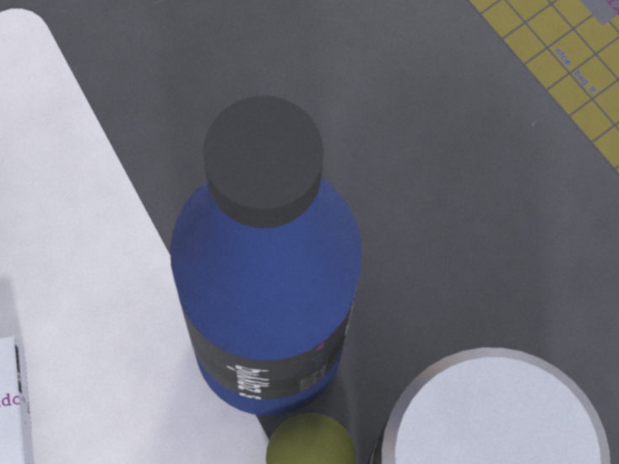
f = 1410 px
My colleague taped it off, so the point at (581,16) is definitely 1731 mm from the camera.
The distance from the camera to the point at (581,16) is 1731 mm.
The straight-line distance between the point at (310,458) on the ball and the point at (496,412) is 103 mm.
